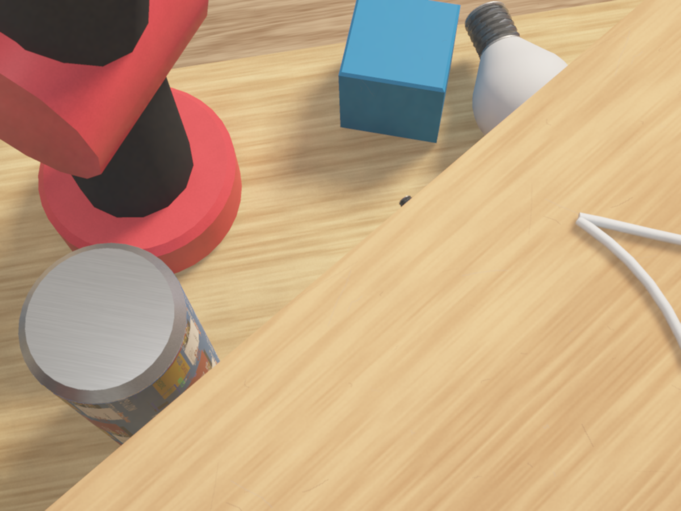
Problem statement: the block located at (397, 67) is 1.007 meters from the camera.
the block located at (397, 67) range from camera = 1.007 meters
